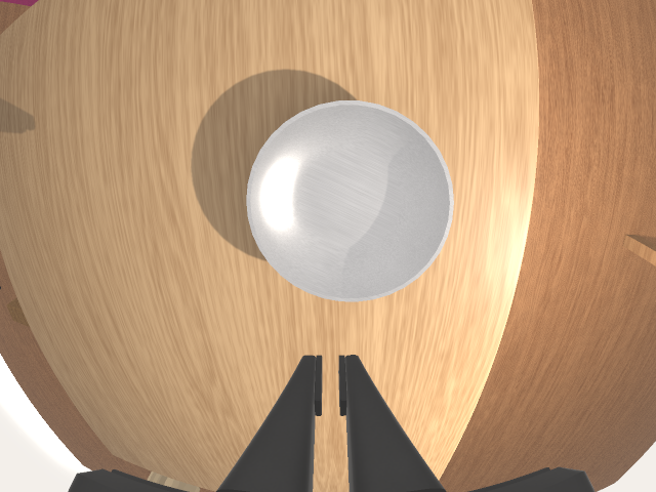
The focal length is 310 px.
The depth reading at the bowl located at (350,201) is 227 mm.
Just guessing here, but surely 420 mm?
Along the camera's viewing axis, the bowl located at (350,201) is 227 mm out.
